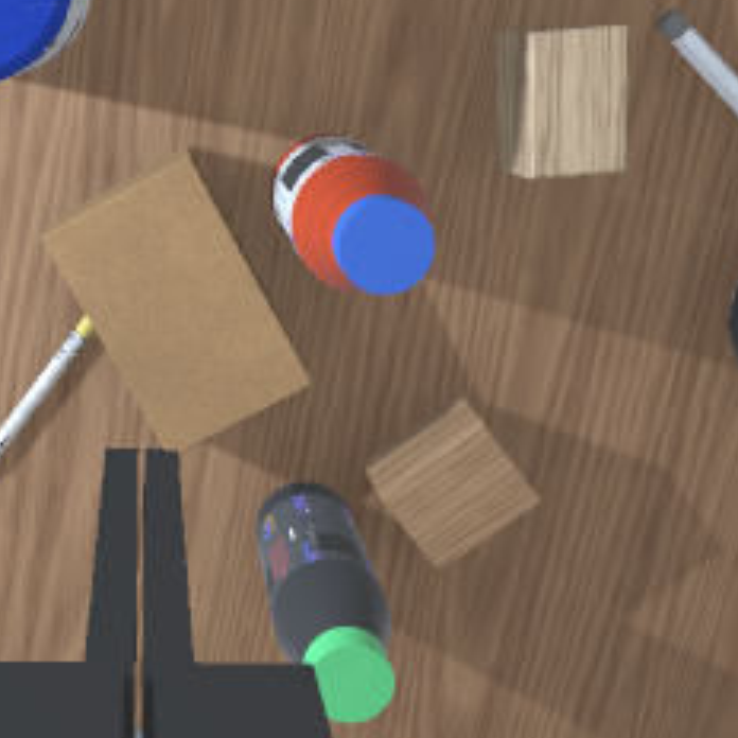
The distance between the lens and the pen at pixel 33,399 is 488 mm.
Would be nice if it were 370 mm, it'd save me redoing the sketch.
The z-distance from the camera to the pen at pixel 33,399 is 488 mm.
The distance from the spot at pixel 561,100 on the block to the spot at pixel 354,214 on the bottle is 131 mm.
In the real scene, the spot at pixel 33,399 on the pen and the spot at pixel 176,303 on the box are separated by 87 mm, point to point.
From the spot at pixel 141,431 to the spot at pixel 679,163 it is 255 mm.
